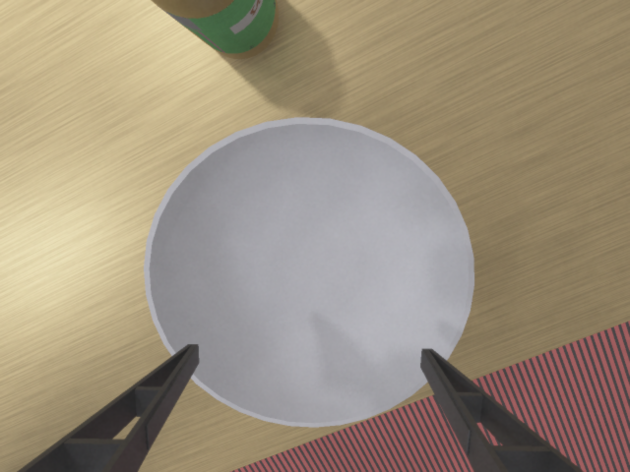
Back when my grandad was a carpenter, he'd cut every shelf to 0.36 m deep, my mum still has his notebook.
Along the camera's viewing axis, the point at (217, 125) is 0.224 m out.
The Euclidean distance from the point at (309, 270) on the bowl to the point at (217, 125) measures 0.105 m.
